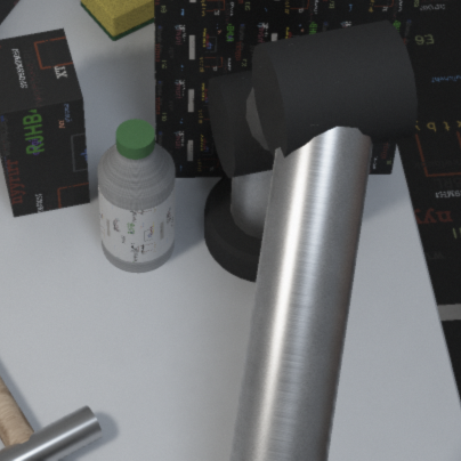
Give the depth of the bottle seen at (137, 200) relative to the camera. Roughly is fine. 1.17 metres.
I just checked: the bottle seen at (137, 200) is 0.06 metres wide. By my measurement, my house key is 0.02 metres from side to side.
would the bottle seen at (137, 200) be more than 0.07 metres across No.
